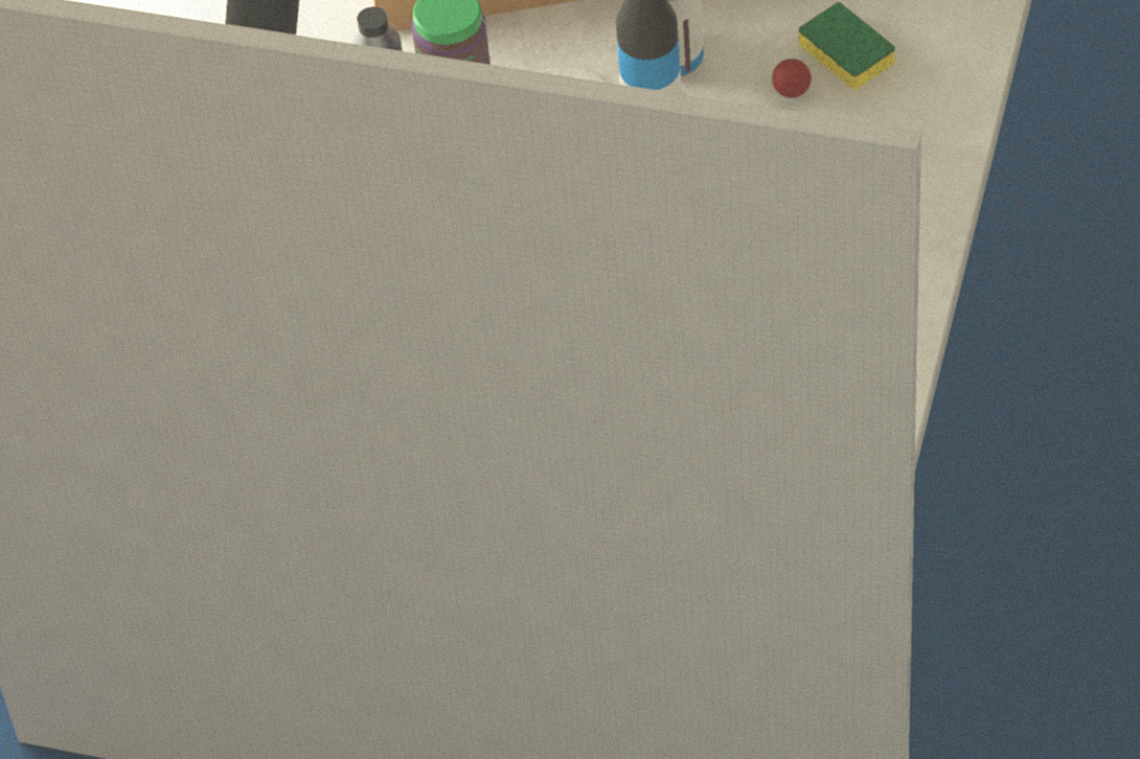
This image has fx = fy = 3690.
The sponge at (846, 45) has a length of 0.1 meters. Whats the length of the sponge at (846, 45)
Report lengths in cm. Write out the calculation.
True size ≈ 10.0 cm (given)
There's nothing to calculate: the length is 10.0 cm.
